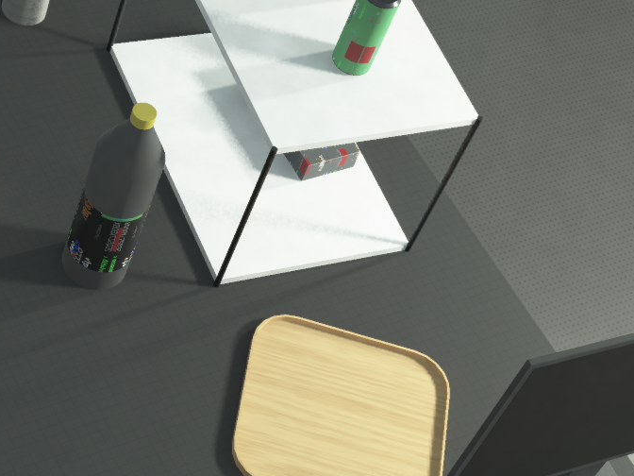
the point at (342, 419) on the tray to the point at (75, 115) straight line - 0.6 meters
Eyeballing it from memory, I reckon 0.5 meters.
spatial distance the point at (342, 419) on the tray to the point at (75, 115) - 0.6 meters
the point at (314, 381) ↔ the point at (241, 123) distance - 0.4 meters
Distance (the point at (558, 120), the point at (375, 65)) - 1.7 meters
